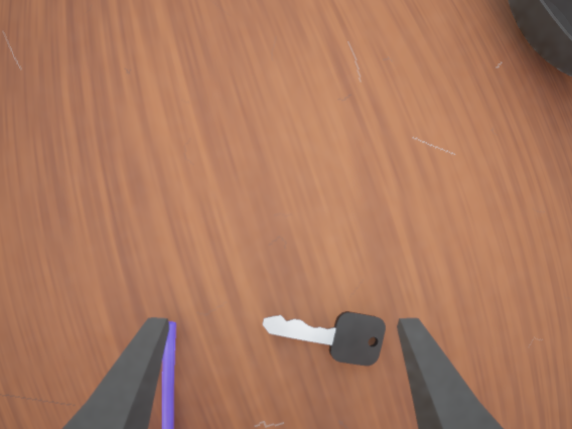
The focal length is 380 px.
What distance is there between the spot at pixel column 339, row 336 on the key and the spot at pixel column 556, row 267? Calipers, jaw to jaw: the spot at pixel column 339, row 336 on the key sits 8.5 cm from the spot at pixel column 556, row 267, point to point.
Using the given value, 8.5 cm.
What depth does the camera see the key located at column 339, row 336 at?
The camera is 9.8 cm from the key located at column 339, row 336.
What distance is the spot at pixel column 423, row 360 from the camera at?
7 cm.
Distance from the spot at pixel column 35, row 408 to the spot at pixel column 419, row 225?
Straight line: 13.1 cm.
